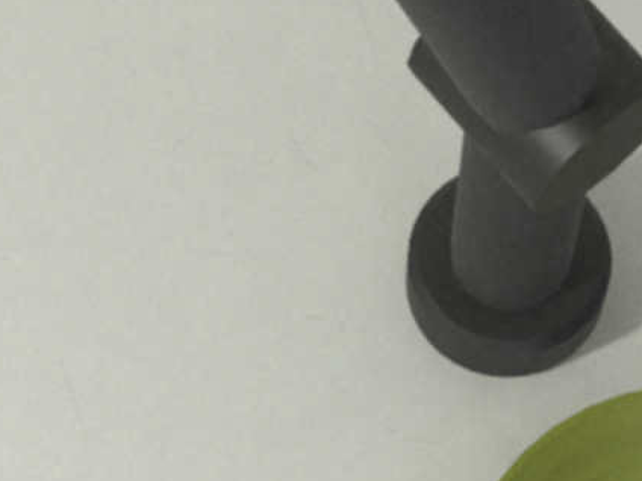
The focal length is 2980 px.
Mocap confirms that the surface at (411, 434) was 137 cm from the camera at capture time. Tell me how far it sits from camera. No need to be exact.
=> 137 cm.
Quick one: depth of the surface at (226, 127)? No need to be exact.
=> 142 cm.
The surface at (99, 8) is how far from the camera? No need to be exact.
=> 144 cm.
